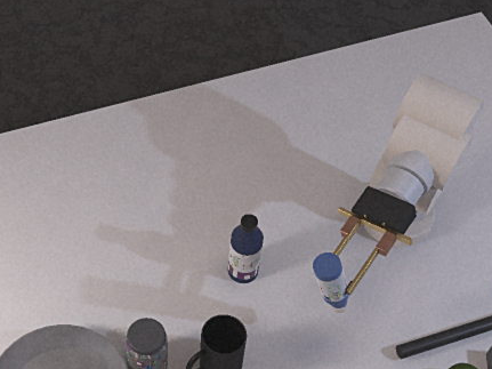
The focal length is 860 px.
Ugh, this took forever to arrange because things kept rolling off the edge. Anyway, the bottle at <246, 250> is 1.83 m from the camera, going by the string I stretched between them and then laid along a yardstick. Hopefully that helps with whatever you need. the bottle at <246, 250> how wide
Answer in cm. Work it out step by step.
Distance ≈ 183.0 cm, as given
Edge pixels: (230, 246), (260, 250)
Apparent size = √((260 − 230)² + (250 − 246)²) = 30 px
True size = distance × apparent size ÷ focal length = 183.0 × 30 ÷ 860 = 6.4 cm
